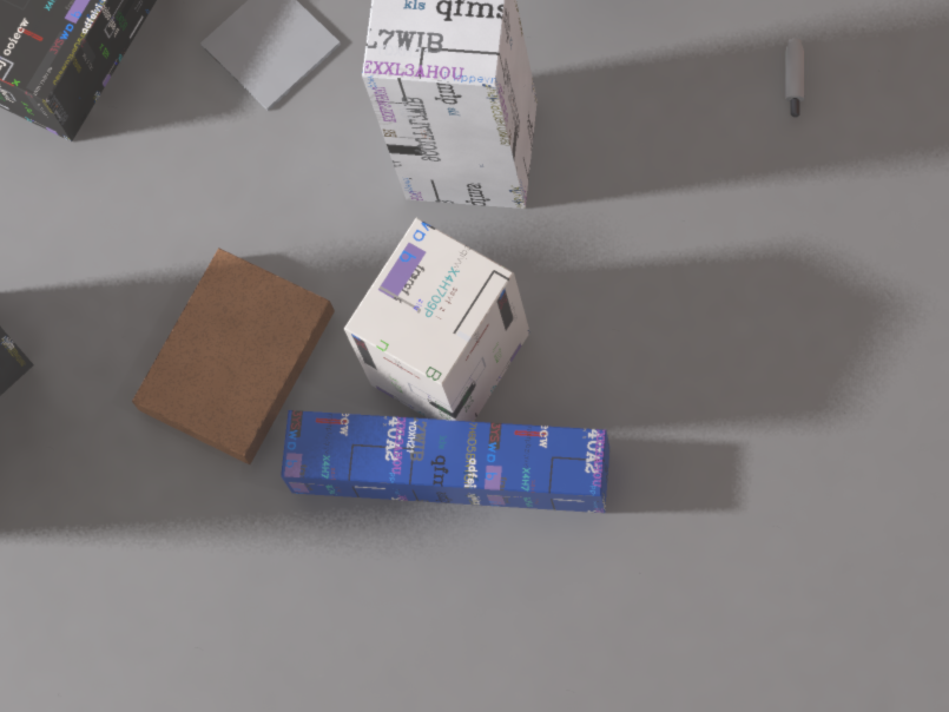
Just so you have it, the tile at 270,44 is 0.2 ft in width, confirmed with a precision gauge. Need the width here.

0.2 ft

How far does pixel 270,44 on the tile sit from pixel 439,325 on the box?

approximately 0.9 ft

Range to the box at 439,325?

approximately 5.5 ft

